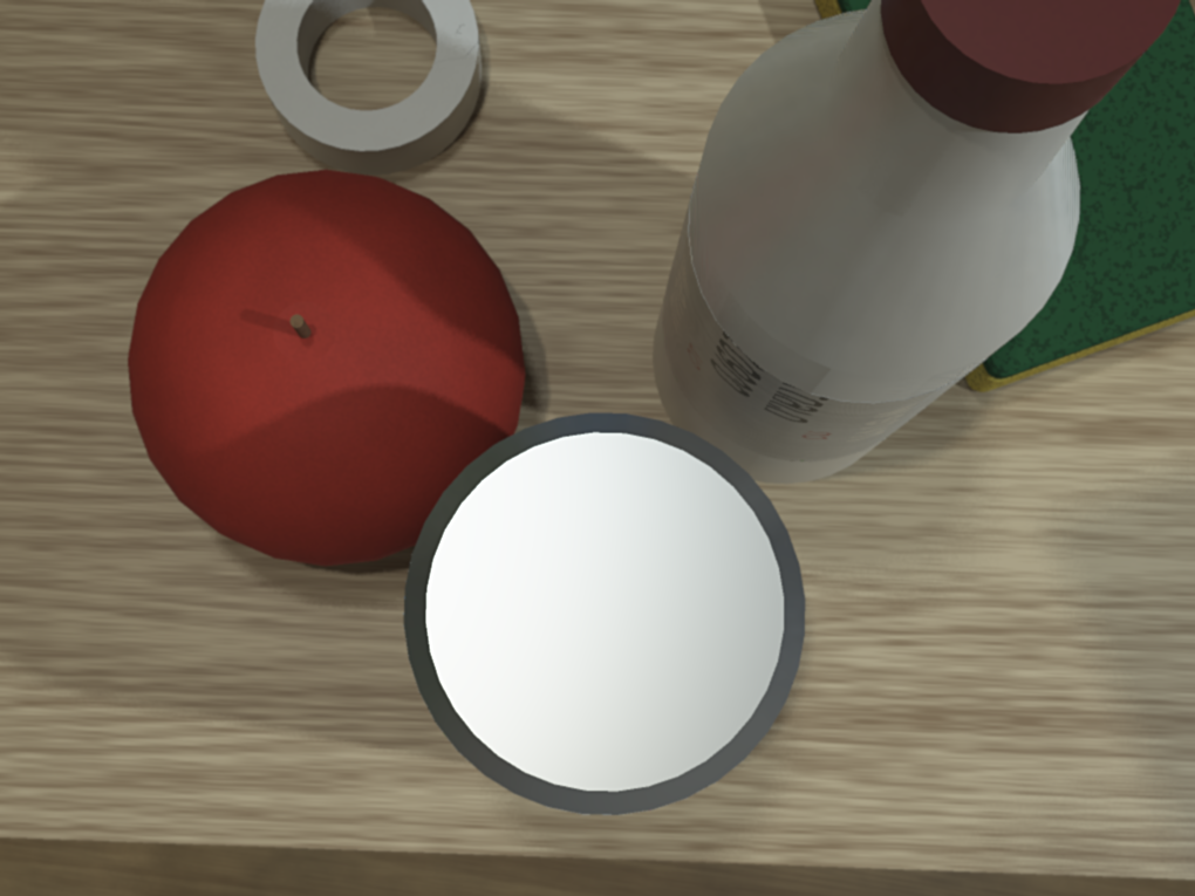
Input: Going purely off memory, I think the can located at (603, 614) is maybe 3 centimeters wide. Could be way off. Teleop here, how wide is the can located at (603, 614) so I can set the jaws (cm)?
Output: 6.5 centimeters.
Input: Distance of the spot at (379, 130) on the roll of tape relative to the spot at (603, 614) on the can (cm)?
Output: 16.1 centimeters.
